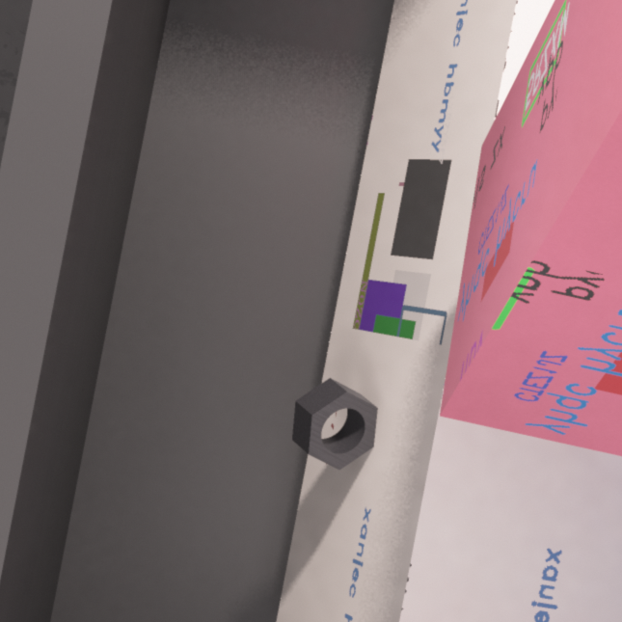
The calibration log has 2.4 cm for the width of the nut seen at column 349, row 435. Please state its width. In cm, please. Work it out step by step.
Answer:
Physical size = 2.4 cm (your figure)
Answer: 2.4 cm
